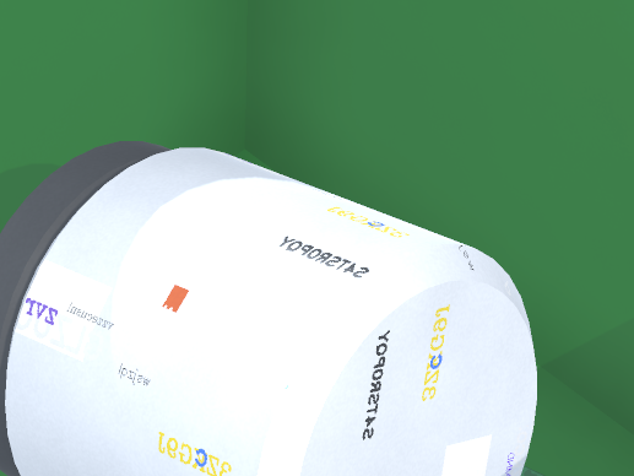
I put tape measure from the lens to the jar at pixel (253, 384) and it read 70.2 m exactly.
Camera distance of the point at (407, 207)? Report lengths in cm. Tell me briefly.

About 91.8 cm from the camera.

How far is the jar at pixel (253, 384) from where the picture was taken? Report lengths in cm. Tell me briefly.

About 70.2 cm, going by the photo. Is 70.2 m a typo?

